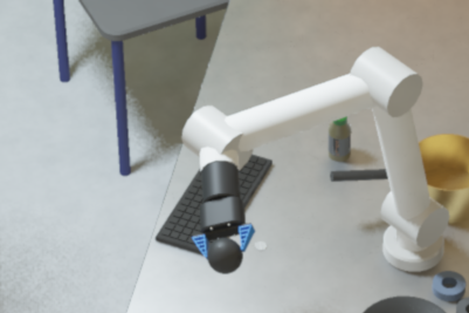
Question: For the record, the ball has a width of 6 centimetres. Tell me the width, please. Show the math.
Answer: True size = 6.0 cm (your figure)
There's nothing to calculate: the width is 6.0 cm.
